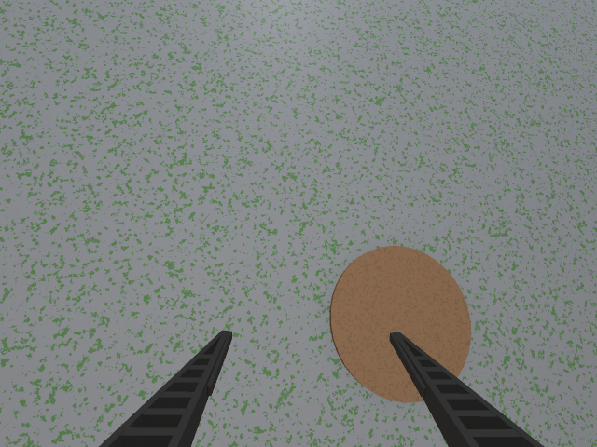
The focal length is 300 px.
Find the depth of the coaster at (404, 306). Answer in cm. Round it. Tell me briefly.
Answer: Around 20 cm.
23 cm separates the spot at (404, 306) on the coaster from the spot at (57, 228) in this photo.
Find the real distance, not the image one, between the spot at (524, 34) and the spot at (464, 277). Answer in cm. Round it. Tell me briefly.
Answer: Straight line: 28 cm.
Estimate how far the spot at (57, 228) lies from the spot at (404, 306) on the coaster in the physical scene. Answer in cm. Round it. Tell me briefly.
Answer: It comes to 23 cm.
